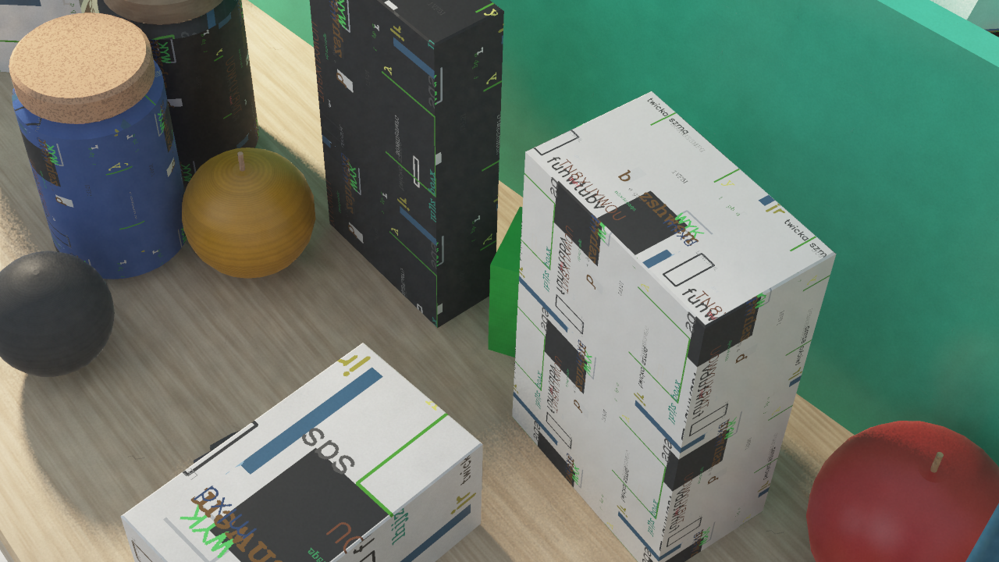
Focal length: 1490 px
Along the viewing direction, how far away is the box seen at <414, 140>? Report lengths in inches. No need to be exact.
25 inches
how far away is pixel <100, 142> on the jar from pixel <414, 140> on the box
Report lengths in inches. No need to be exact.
5 inches
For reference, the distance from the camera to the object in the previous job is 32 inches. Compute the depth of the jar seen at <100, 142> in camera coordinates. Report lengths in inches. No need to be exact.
26 inches
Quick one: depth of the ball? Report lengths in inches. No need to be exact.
25 inches
